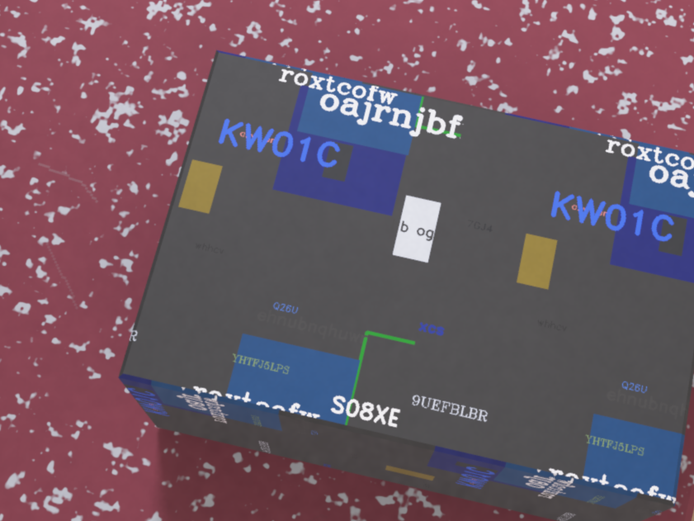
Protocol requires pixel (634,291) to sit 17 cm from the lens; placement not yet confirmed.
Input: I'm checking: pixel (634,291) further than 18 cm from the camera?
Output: Yep
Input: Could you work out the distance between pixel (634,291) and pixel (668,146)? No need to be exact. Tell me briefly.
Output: My estimate is 8 cm.
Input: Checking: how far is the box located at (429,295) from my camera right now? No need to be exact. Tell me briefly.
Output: Its depth is about 22 cm.
